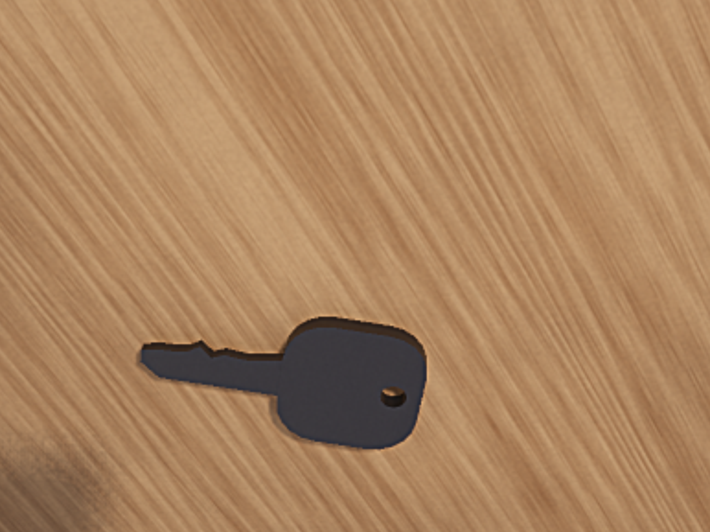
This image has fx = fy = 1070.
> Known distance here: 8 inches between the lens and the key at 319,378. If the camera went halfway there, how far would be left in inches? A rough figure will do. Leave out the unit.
4
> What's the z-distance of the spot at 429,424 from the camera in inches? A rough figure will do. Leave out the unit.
8
